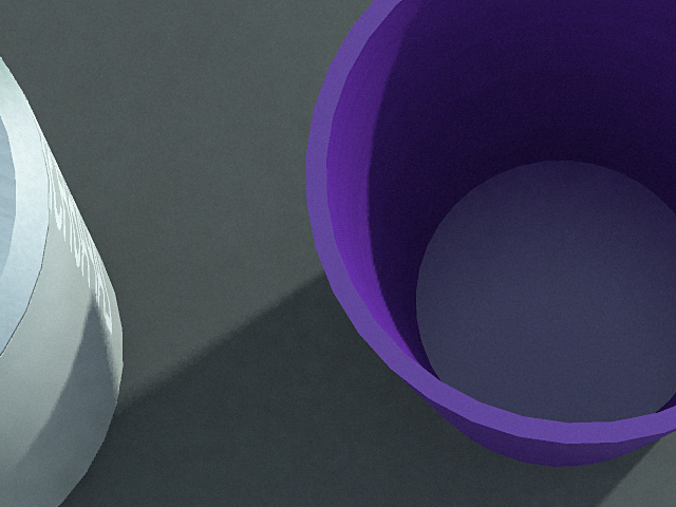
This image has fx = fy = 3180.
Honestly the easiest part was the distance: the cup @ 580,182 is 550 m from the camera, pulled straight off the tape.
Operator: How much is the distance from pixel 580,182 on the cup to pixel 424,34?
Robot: ~75 mm
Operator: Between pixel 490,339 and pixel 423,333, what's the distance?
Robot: ~12 mm
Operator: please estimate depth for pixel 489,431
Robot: ~465 mm
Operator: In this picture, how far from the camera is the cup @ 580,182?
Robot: It looks closer to 547 mm, so I'd double-check that 550 m.
